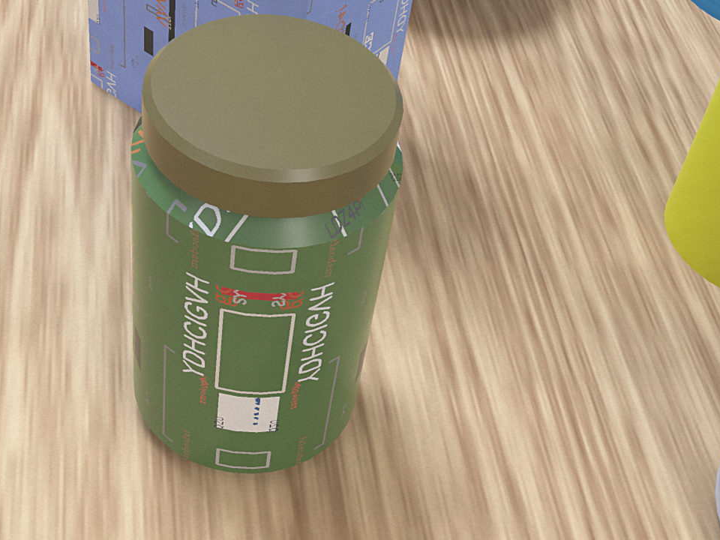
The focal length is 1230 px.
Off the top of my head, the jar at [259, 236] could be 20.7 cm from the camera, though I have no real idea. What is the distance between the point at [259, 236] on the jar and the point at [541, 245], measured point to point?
Roughly 17.7 cm.
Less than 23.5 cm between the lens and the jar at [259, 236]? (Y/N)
N.
